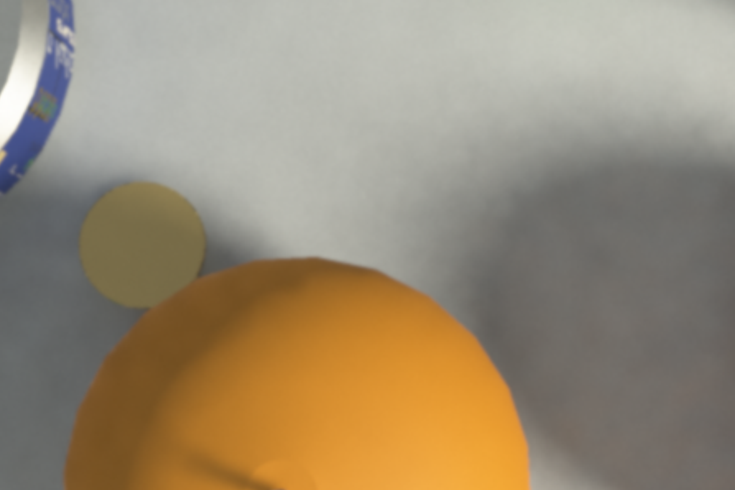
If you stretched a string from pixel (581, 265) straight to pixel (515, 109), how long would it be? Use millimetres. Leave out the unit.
34
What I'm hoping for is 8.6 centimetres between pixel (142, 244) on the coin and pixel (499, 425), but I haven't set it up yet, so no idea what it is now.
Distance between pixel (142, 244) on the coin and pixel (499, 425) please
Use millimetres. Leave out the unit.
94
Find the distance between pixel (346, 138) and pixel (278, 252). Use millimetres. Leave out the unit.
26
